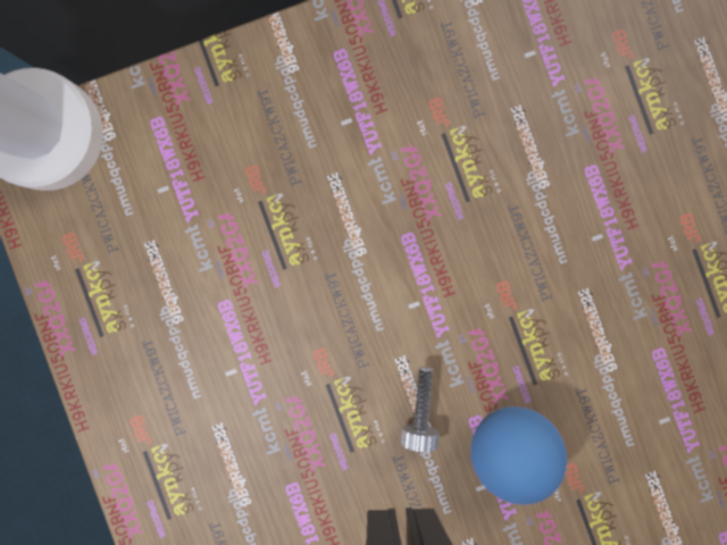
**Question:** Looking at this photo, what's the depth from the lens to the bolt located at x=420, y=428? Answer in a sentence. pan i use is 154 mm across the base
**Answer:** Measured from the camera, the bolt located at x=420, y=428 is 373 mm away.

